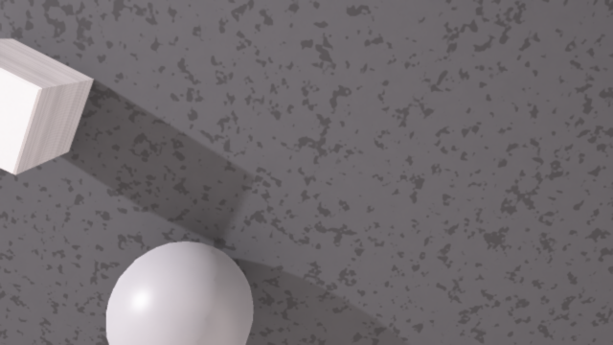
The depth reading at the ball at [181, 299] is 15 cm.
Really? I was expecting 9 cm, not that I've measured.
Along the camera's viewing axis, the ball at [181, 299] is 15 cm out.
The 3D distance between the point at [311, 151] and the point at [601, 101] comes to 12 cm.
